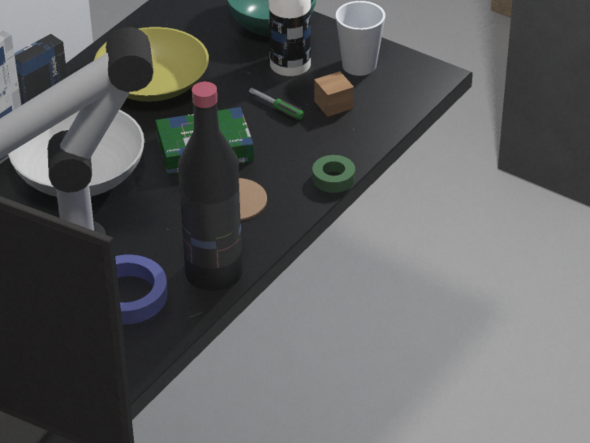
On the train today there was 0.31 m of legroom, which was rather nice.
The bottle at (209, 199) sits 2.24 m from the camera.
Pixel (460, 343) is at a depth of 3.37 m.
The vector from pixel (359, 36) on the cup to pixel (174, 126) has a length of 0.31 m.
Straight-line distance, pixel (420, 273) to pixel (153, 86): 1 m.
